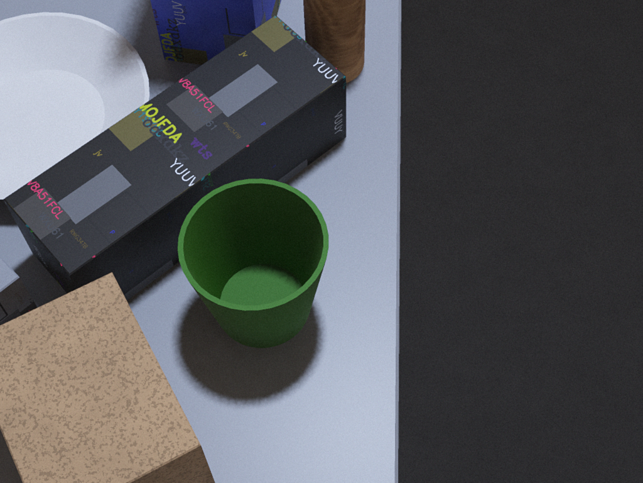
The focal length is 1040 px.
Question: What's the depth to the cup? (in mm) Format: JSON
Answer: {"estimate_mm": 639}

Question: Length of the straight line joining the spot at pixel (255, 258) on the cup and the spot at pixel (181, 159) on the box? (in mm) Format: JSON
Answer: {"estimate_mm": 78}

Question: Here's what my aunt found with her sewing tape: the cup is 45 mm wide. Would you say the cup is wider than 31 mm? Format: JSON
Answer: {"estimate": true}

